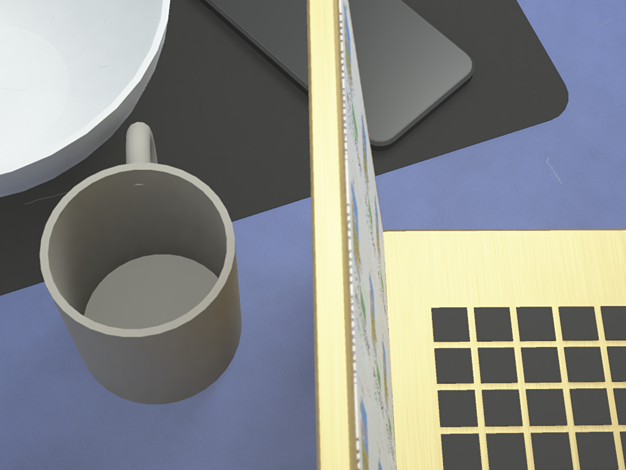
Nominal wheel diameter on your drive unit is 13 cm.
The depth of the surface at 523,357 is 44.9 cm.
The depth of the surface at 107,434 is 44.1 cm.
